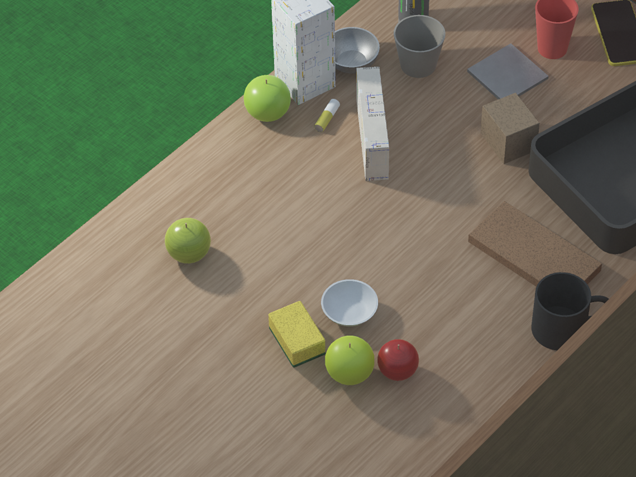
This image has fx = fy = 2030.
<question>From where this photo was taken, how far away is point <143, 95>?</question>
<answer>4.78 metres</answer>
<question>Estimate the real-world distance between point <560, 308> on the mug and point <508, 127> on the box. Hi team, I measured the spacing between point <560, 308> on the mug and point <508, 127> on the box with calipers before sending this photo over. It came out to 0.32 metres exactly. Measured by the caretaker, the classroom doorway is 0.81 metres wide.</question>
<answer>0.32 metres</answer>
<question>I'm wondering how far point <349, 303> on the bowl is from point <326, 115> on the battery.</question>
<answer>0.37 metres</answer>
